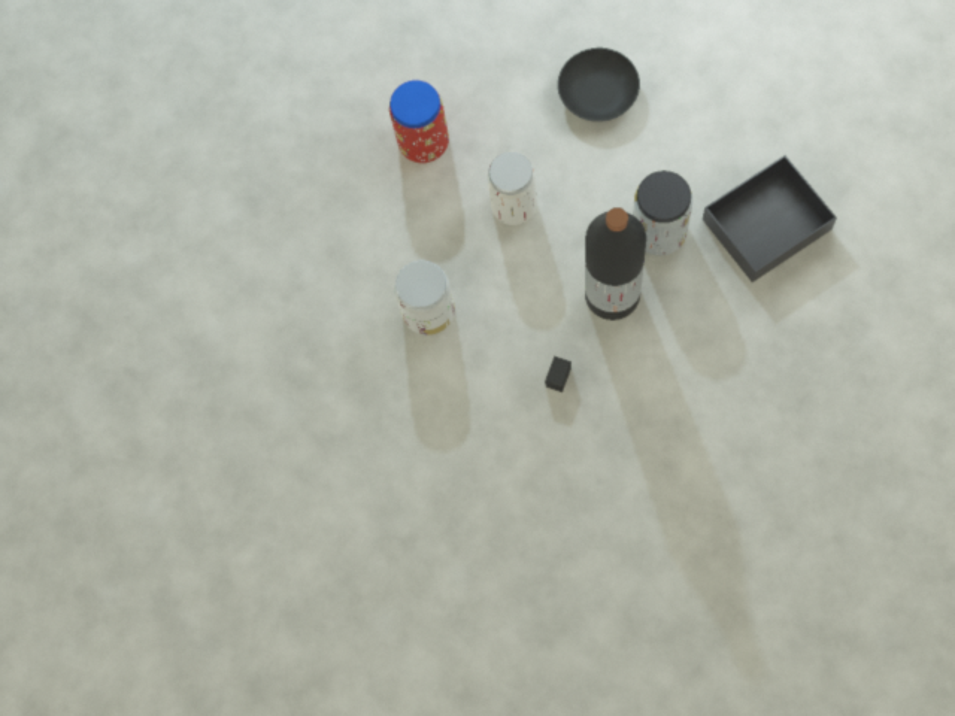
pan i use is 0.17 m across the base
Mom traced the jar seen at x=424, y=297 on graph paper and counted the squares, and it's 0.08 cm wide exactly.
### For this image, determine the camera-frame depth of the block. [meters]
about 2.26 m

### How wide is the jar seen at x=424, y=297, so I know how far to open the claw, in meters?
Roughly 0.08 m. The 0.08 cm figure must have the wrong number or unit.

